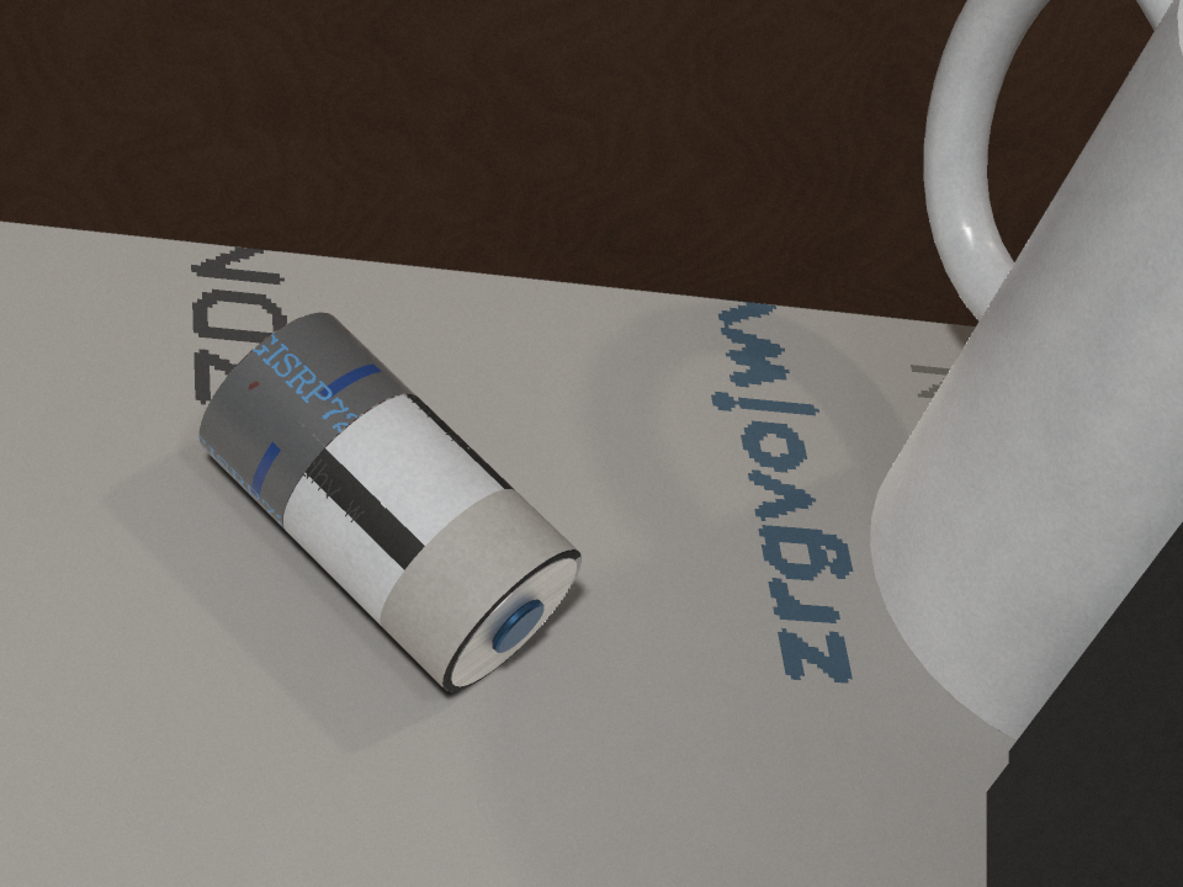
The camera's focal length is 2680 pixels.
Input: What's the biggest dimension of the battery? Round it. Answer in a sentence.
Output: The true length of the battery, not its pixel size, is 5 cm.
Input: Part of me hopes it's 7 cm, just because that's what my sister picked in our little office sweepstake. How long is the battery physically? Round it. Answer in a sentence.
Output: The overall length of the battery works out to 5 cm.
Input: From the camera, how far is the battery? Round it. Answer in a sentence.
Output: Measured from the camera, the battery is 35 cm away.
